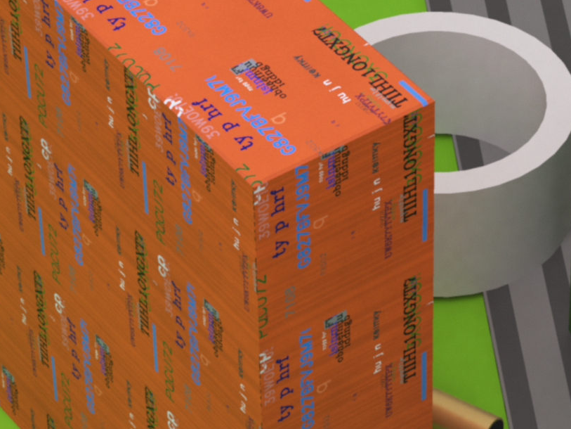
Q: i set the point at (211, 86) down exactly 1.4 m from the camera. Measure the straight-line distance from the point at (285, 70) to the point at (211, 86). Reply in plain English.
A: It comes to 0.03 m.
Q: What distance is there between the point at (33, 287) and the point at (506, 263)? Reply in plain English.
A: Straight line: 0.256 m.
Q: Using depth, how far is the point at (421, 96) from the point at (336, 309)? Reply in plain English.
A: It comes to 0.095 m.
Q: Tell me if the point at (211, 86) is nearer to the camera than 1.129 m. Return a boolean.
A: false
